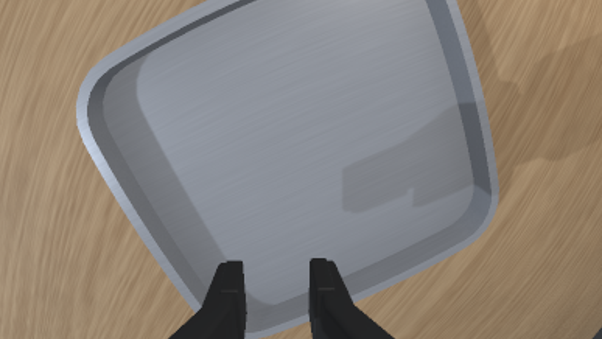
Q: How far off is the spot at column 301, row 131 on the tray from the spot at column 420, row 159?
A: 6.4 centimeters
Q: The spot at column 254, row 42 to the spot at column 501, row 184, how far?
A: 16.4 centimeters
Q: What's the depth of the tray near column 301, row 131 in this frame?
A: 15.4 centimeters
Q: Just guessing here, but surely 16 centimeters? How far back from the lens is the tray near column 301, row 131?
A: 15.4 centimeters
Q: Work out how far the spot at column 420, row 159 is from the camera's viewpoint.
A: 16.8 centimeters
